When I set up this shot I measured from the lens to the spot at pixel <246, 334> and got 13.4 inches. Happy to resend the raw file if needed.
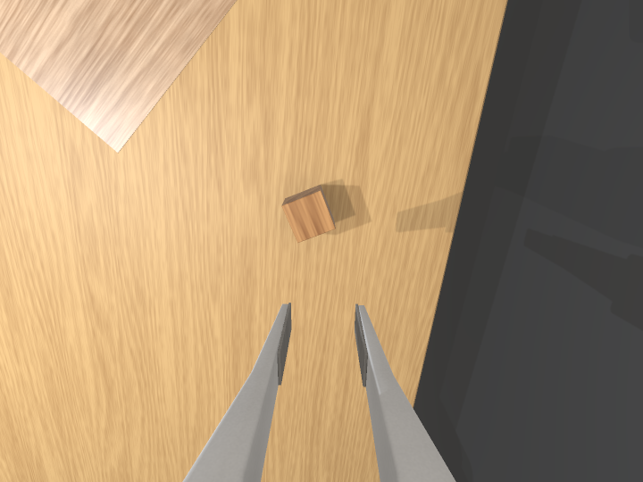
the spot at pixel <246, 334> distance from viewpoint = 13.4 inches
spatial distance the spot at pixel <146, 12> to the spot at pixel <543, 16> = 18.3 inches
